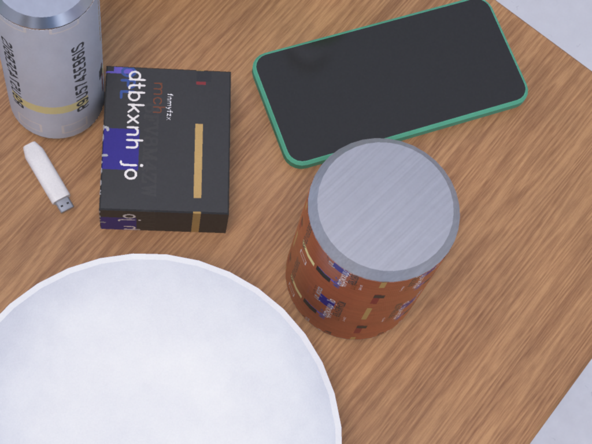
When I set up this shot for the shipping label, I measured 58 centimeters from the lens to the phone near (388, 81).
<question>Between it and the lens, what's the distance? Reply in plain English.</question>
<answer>From what you told me, 58 centimeters.</answer>
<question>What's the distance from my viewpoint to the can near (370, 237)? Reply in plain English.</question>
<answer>The depth is 46.9 centimeters.</answer>
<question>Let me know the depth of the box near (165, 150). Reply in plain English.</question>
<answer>That's 53.8 centimeters.</answer>
